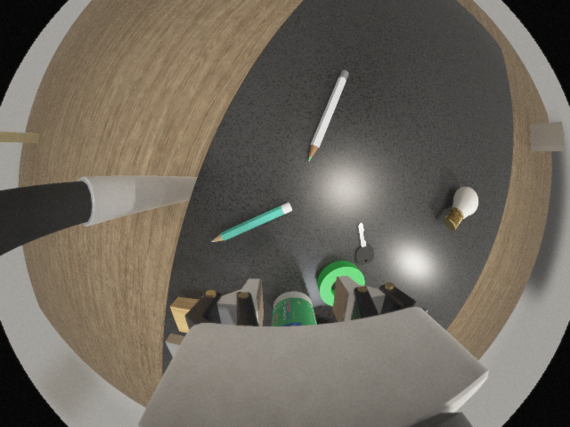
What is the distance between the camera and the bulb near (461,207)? Close to 0.193 meters.
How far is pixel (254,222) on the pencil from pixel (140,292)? It comes to 1.293 meters.
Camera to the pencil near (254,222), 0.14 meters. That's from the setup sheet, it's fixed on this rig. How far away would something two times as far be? That comes to 0.28 meters.
